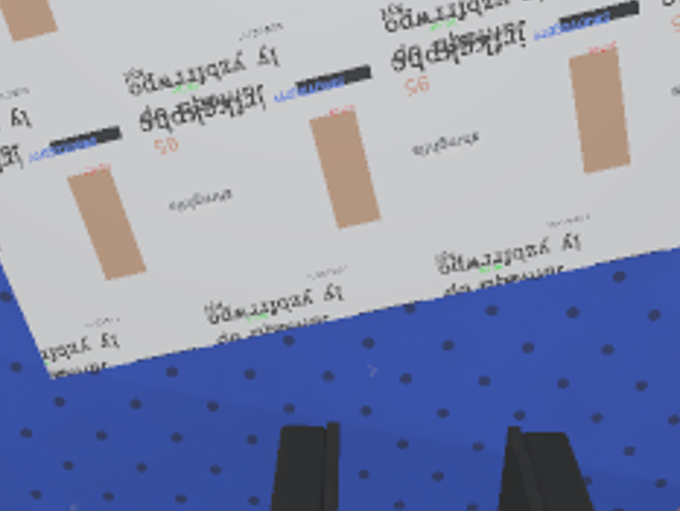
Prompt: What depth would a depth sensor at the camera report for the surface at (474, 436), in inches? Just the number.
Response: 11.1

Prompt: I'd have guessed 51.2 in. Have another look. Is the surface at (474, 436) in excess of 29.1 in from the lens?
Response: No.

